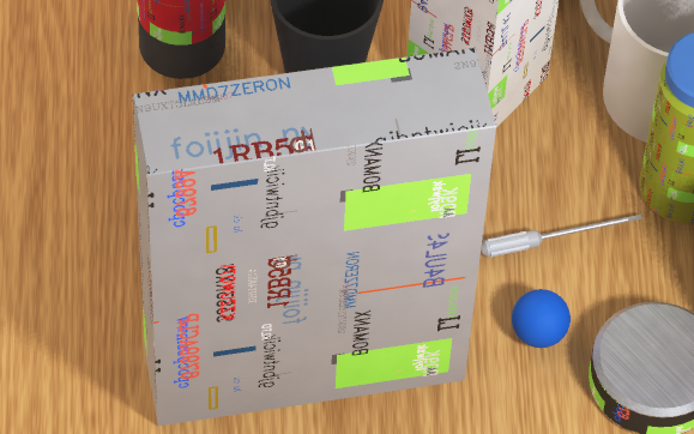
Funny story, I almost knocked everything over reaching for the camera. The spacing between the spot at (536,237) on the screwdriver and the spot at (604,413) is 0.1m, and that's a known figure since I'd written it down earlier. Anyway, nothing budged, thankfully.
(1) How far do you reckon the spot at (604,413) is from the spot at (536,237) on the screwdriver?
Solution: 0.1m
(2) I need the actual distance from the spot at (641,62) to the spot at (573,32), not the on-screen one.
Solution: approx. 0.09m
